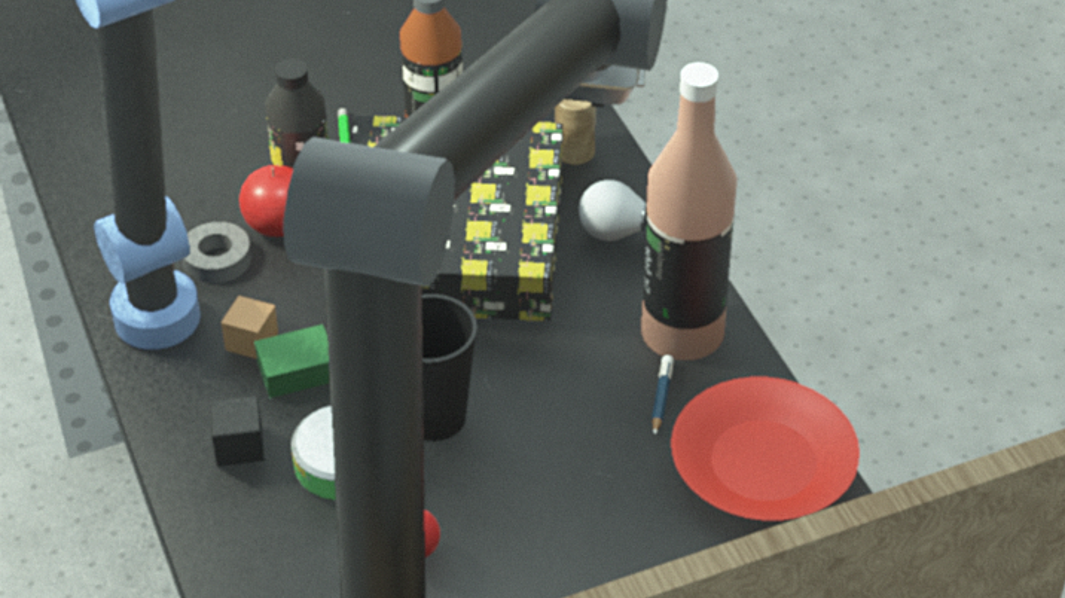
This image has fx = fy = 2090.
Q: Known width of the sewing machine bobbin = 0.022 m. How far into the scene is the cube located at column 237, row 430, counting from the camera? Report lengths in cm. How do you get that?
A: Actual span ≈ 4.2 cm
Edges: (211, 434), (261, 428)
Span in pixels = √((261 − 211)² + (434 − 428)²) = 50 px
Depth = focal length × actual span / span in pixels = 2090 × 4.2 / 50 = 175.6 cm
